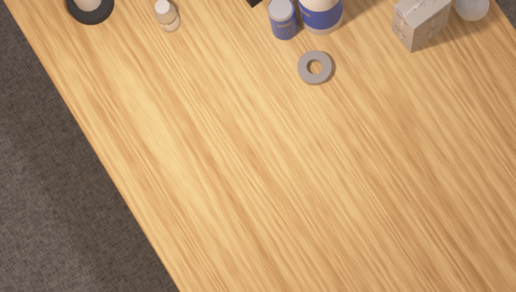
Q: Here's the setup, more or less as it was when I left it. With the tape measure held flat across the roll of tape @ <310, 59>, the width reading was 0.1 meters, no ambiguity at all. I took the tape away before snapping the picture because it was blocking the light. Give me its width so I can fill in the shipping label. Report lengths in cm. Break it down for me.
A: Real size ≈ 10.0 cm (given)
There's nothing to calculate: the width is 10.0 cm.
